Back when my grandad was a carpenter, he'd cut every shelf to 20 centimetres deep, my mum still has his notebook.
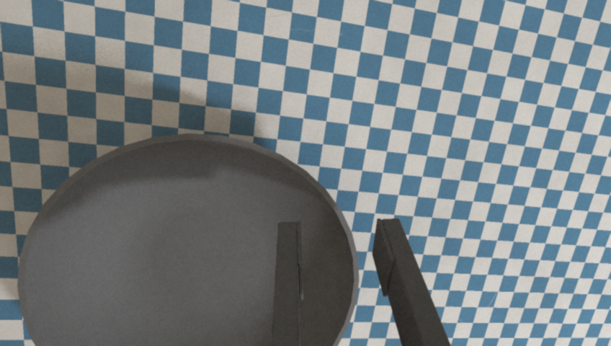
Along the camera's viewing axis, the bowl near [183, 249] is 20.1 centimetres out.
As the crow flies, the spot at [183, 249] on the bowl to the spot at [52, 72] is 11.9 centimetres.
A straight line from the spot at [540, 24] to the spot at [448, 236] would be 15 centimetres long.
